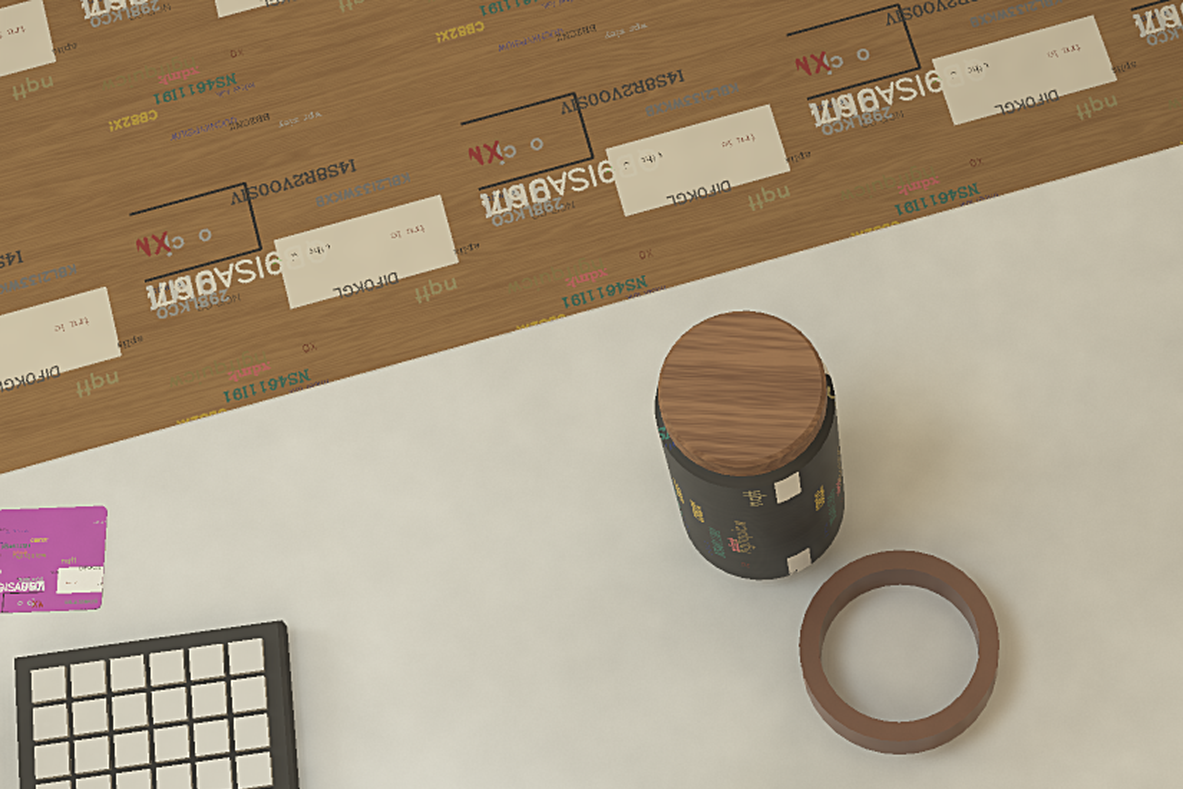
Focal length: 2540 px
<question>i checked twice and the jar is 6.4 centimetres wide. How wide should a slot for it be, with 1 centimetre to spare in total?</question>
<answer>That would be 7.4 centimetres.</answer>
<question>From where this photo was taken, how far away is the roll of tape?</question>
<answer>Depth: 102.3 centimetres.</answer>
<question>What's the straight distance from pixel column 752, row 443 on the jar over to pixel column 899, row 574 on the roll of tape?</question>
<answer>I get 12.4 centimetres.</answer>
